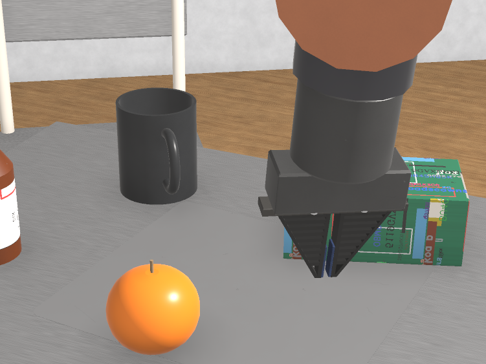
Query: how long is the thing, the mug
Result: 12 cm.
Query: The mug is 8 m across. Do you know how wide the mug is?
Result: Roughly 8 cm. The 8 m figure must have the wrong number or unit.
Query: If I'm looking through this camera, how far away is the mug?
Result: 92 cm.
